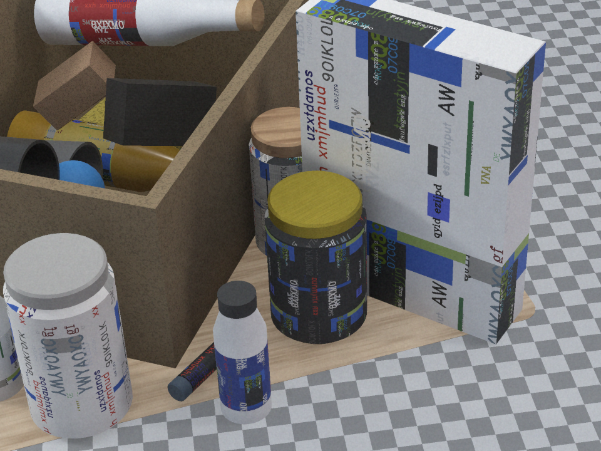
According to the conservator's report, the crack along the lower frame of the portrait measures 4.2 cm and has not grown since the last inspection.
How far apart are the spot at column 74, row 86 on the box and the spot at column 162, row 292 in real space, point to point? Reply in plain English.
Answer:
Approximately 30.2 cm.
